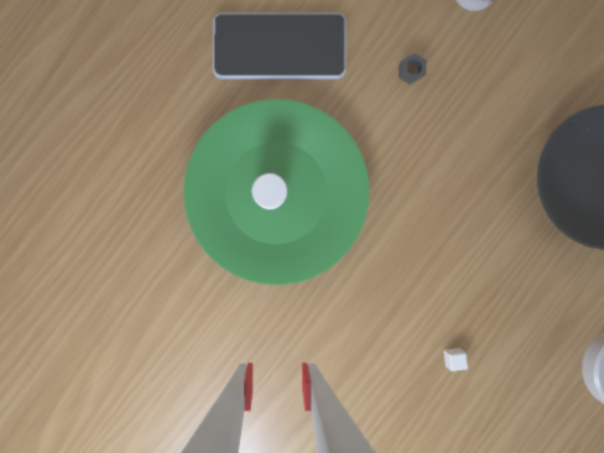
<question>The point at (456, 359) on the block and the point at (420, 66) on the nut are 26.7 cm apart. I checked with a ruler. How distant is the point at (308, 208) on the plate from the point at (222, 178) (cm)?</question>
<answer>8.5 cm</answer>
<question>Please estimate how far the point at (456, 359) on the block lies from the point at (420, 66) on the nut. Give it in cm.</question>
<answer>26.7 cm</answer>
